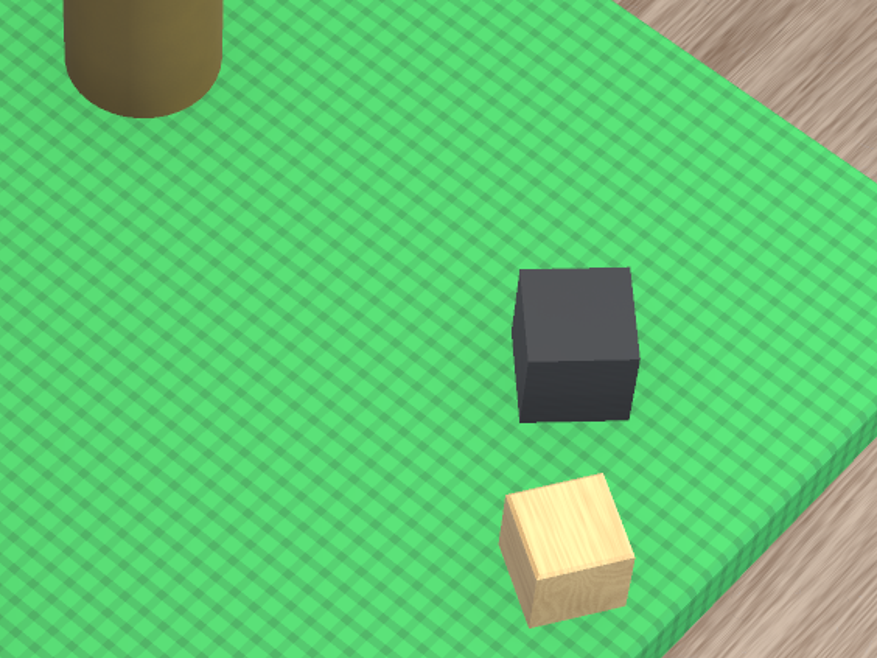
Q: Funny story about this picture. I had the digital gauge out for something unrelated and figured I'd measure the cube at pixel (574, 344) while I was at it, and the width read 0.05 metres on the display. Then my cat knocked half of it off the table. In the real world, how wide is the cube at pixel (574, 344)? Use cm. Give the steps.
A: True size ≈ 5.0 cm (from the question)
There's nothing to calculate: the width is 5.0 cm.
